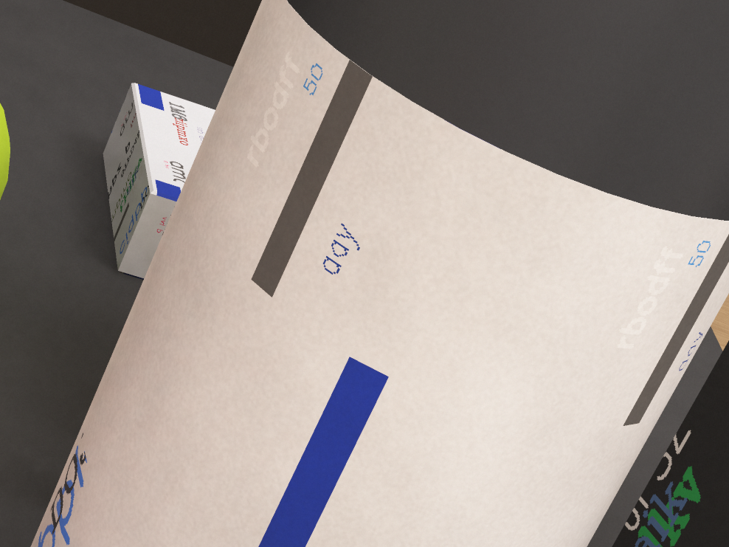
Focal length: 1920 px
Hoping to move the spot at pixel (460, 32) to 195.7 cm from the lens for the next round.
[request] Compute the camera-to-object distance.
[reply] Around 26.4 cm.
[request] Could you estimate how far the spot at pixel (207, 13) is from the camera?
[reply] Around 88.4 cm.
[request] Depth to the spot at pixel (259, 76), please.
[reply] Around 29 cm.
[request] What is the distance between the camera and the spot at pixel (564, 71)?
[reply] Around 26.2 cm.
